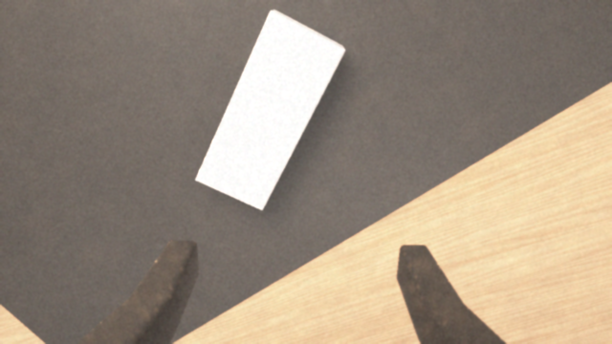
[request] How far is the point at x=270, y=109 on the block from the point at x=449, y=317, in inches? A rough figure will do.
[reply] The vector from the point at x=270, y=109 on the block to the point at x=449, y=317 has a length of 6 inches.
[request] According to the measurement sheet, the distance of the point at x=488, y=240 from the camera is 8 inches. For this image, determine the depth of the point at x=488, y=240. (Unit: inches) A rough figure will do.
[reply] The depth of the point at x=488, y=240 is 8 inches.
